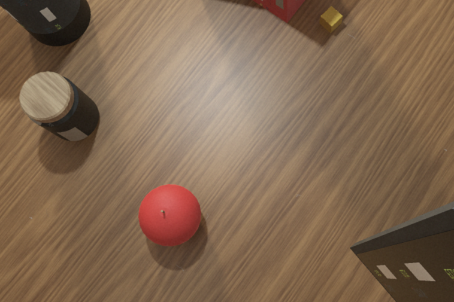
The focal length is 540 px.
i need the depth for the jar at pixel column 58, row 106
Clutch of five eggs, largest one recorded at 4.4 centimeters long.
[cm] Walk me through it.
Real size ≈ 6.2 cm
Opposite edges: (46, 128), (73, 83)
Apparent size = sqrt((73 - 46)^2 + (128 - 83)^2) = 52 px
Distance = focal length * real size / apparent size = 540 * 6.2 / 52 = 64.4 cm
